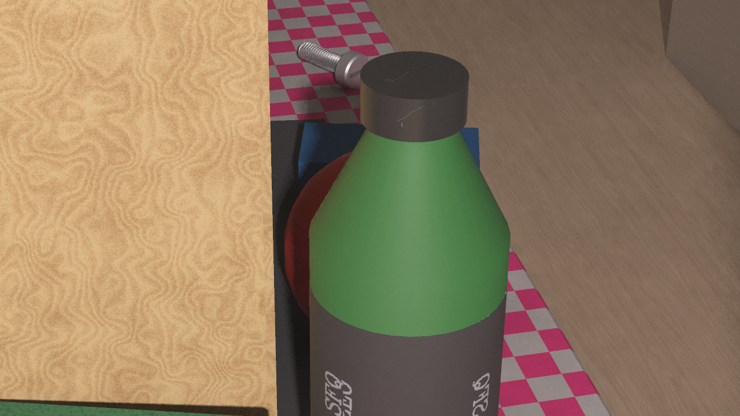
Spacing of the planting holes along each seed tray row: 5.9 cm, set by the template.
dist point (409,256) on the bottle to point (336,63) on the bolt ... 37.2 cm
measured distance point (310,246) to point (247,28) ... 7.5 cm
